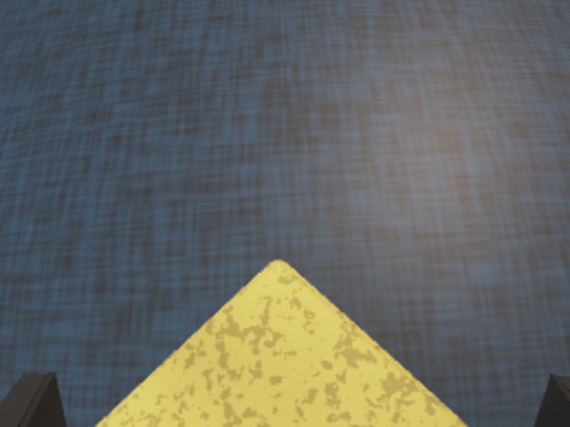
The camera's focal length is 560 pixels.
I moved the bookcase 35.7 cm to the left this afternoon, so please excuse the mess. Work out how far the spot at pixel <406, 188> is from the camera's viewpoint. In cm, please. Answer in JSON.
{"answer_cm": 17.9}
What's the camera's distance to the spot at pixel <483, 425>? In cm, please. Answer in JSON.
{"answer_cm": 14}
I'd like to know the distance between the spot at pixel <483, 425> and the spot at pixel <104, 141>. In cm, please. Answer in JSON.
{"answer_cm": 15.8}
